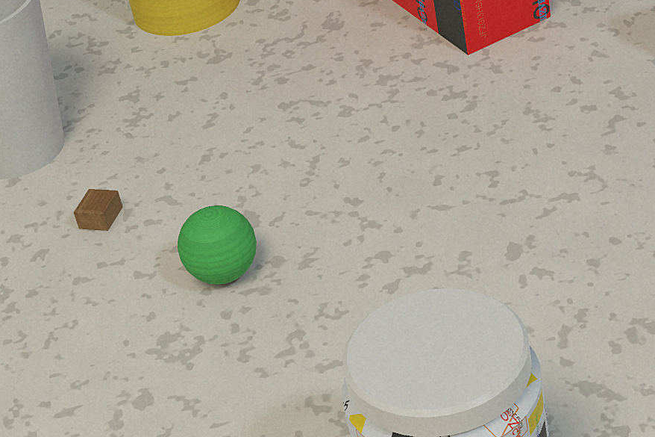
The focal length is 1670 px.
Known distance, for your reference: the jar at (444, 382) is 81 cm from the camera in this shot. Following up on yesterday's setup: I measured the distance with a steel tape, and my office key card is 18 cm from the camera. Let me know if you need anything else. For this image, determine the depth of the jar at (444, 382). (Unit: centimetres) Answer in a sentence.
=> Along the camera's viewing axis, the jar at (444, 382) is 81 centimetres out.
